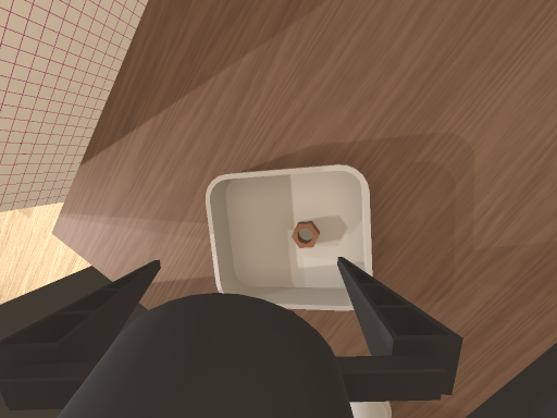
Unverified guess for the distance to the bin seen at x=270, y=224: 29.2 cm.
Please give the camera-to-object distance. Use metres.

About 0.472 m.

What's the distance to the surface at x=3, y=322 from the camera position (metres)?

About 0.581 m.

